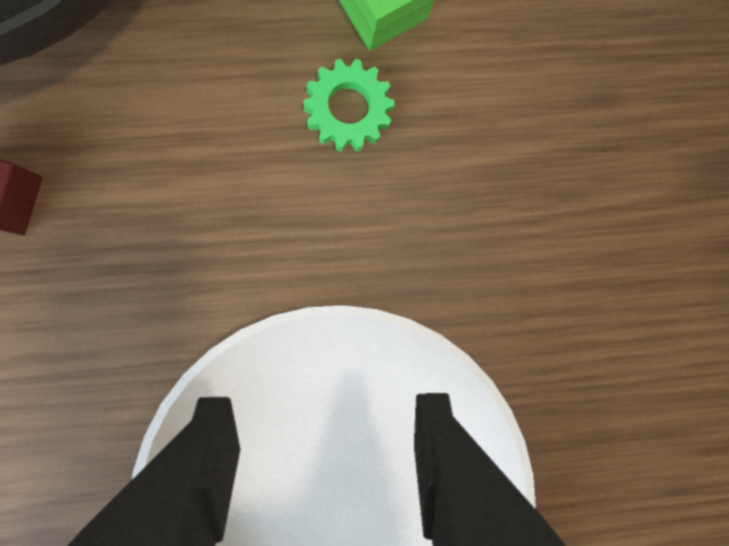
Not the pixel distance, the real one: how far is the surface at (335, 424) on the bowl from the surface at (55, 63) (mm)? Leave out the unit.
175

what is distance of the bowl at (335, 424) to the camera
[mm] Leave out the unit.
225

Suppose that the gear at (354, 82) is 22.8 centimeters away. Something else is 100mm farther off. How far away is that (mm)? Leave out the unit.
328

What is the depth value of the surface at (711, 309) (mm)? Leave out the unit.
244

